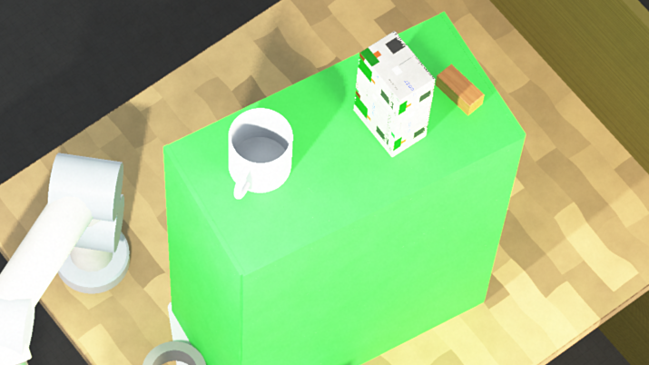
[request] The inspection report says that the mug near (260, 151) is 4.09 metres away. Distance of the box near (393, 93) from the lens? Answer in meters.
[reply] The distance from the camera to the box near (393, 93) is 3.91 metres.
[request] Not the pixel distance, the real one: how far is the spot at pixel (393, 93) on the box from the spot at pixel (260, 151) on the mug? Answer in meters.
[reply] Between the spot at pixel (393, 93) on the box and the spot at pixel (260, 151) on the mug, the distance is 0.29 metres.
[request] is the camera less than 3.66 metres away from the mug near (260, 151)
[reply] No.
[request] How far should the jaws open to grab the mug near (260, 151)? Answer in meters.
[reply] The true width of the mug near (260, 151) is 0.1 metres.
